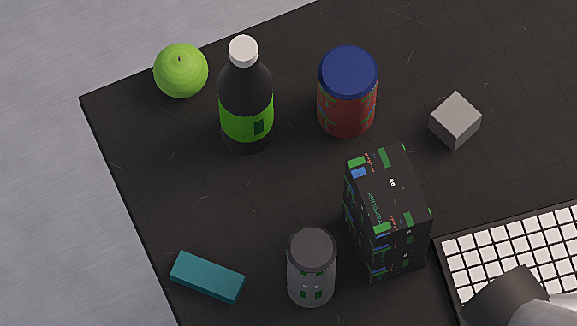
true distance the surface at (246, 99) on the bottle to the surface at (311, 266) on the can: 0.2 metres
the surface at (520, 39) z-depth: 2.44 metres
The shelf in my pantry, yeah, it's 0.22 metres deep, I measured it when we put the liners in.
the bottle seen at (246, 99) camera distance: 2.24 metres
